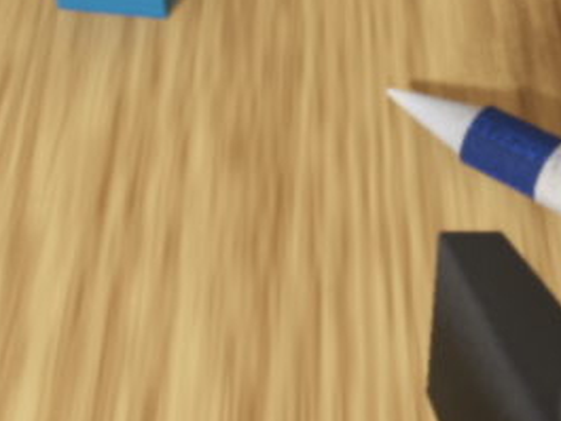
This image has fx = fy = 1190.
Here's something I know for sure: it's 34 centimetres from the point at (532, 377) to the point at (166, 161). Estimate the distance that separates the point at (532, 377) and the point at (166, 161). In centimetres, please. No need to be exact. 34 centimetres.
